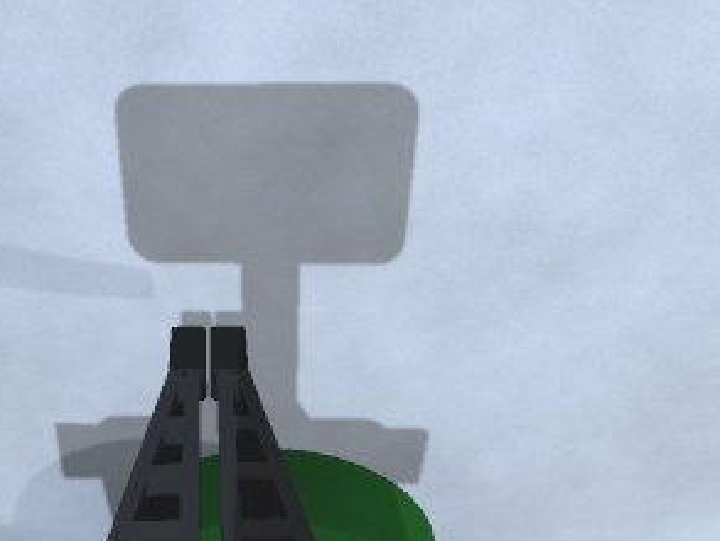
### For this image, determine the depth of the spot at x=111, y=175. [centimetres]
about 14.9cm

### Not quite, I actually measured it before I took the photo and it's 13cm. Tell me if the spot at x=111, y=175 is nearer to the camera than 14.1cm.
yes

